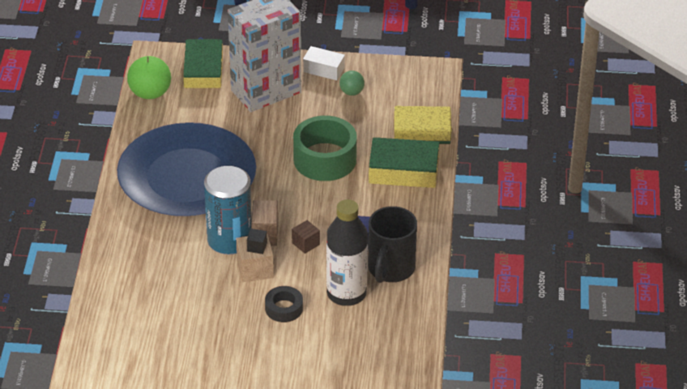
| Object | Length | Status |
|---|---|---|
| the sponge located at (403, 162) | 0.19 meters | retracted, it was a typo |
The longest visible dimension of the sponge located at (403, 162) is 0.1 meters.
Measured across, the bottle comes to 0.06 meters.
